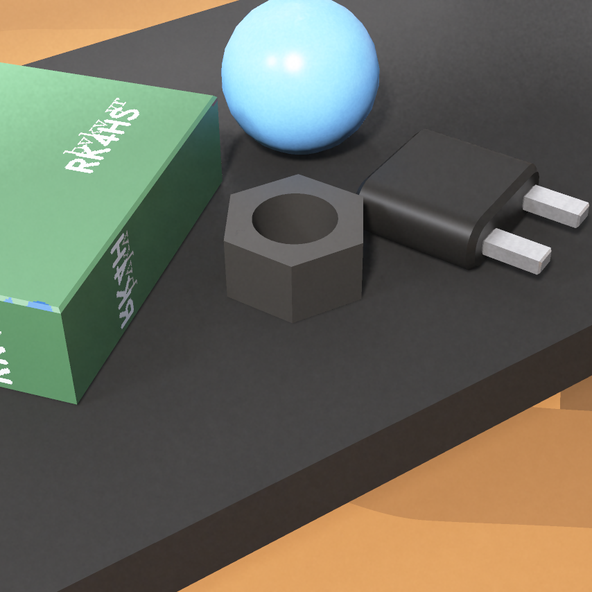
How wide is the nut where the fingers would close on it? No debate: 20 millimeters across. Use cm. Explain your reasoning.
Real span = 2.0 cm, as given
Answer: 2.0 cm
